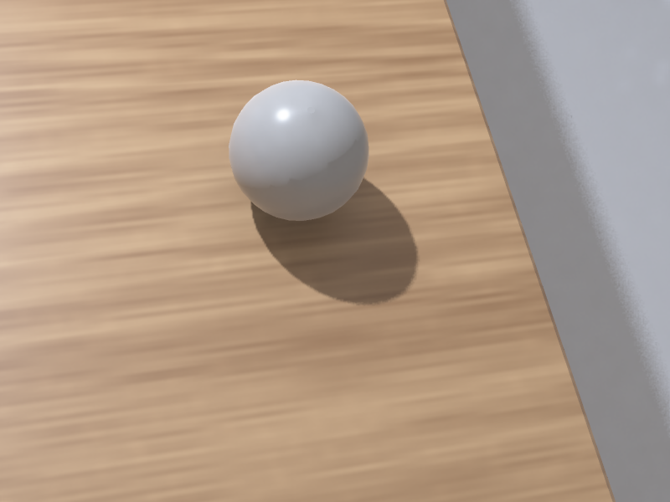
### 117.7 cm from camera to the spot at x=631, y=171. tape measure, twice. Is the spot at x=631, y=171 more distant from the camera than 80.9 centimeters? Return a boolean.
True

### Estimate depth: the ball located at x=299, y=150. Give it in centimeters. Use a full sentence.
In camera coordinates, the ball located at x=299, y=150 has a depth of 34.5 centimeters.

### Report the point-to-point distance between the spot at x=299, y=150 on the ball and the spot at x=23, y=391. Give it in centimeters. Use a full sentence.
Between the spot at x=299, y=150 on the ball and the spot at x=23, y=391, the distance is 9.5 centimeters.

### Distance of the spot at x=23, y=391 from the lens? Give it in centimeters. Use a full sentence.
The z-distance from the camera to the spot at x=23, y=391 is 33.6 centimeters.

